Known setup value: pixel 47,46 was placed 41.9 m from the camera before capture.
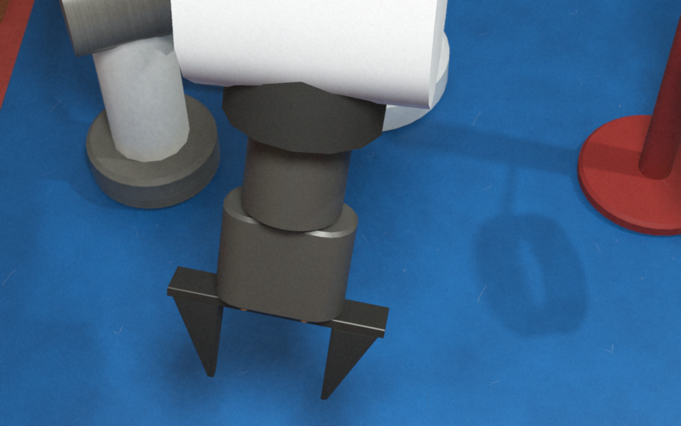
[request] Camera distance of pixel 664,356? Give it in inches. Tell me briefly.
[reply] Its depth is about 33.7 inches.
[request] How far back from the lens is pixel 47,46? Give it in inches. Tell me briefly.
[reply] I think there's been a mix-up: it looks like 41.9 inches, not 41.9 m.
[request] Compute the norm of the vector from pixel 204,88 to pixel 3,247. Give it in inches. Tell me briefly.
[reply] My estimate is 8.8 inches.
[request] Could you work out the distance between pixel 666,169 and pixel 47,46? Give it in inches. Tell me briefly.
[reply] My estimate is 21.5 inches.
